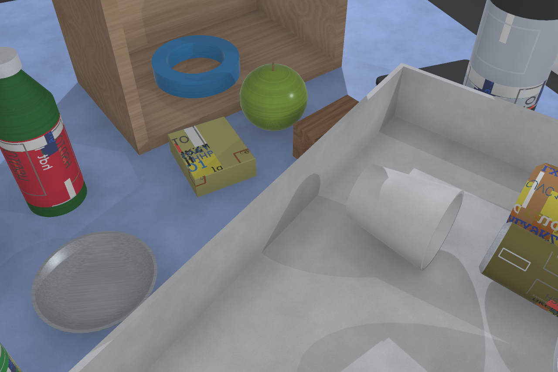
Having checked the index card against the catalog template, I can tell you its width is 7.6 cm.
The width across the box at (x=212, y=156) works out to 8 cm.
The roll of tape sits 67 cm from the camera.
